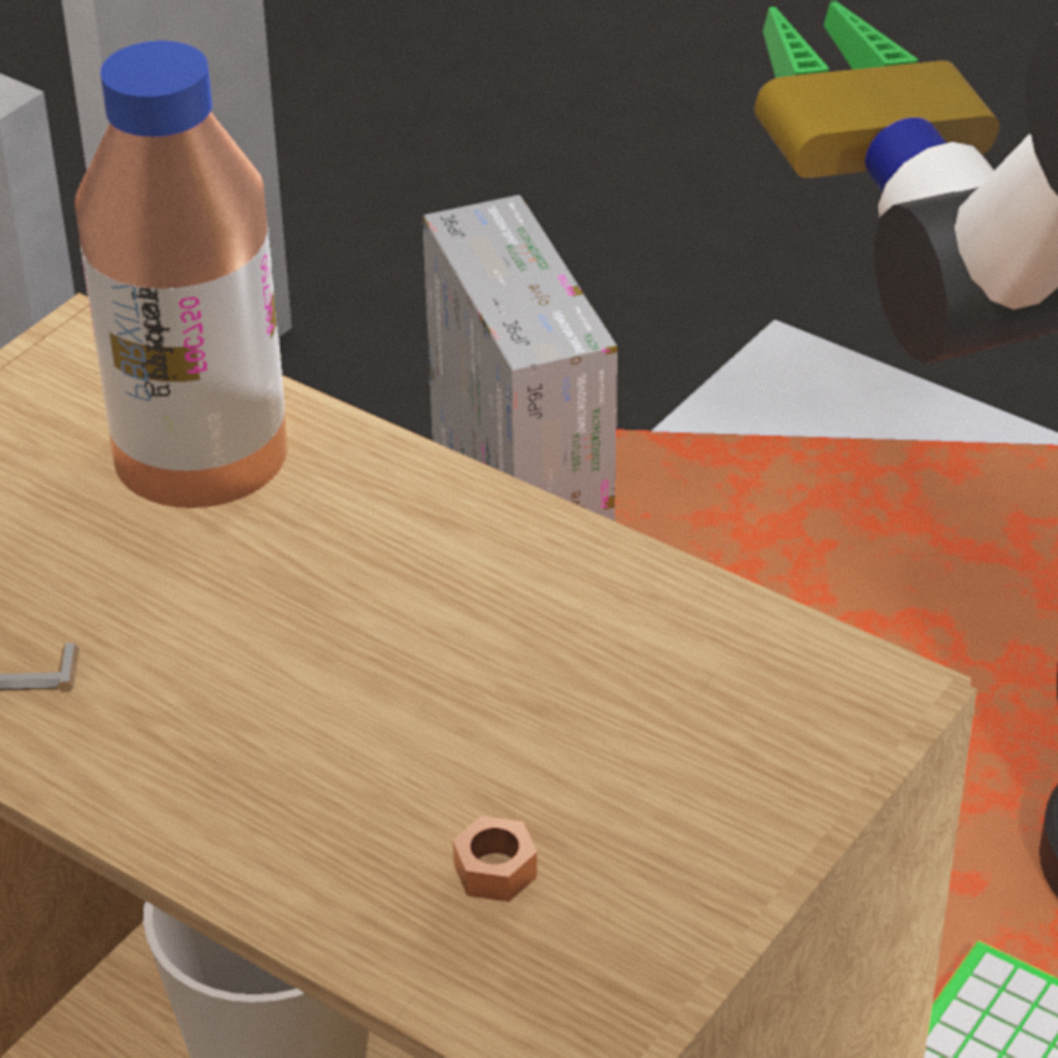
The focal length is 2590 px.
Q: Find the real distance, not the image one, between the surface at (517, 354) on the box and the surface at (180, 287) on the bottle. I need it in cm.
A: 76
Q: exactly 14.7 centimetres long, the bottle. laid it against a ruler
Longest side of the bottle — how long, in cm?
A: 14.7
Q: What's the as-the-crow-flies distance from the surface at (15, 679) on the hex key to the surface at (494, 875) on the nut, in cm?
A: 16.1
